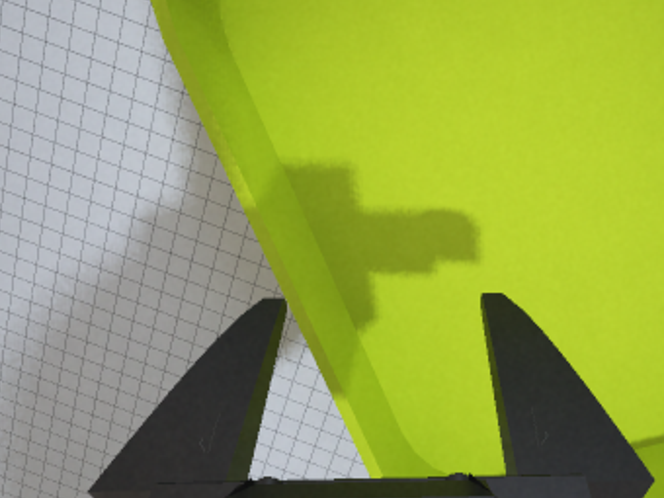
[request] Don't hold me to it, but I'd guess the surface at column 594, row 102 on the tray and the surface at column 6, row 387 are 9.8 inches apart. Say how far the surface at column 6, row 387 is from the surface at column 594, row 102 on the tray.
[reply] 12.6 inches.
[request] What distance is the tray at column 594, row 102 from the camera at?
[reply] 6.1 inches.
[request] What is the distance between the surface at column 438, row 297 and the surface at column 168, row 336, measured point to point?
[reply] 5.3 inches.
